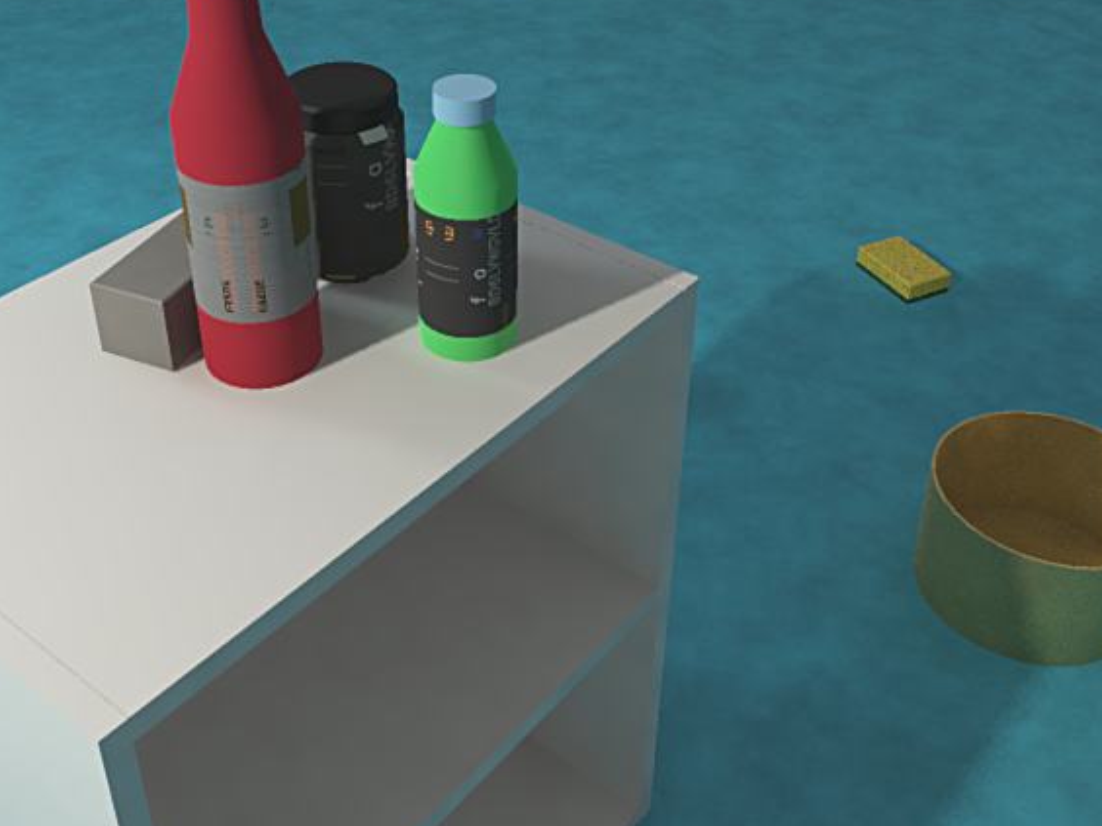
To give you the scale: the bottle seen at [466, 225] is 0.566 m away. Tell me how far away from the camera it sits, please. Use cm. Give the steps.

Distance from the camera = 56.6 cm (your figure)
So the depth is 56.6 cm.
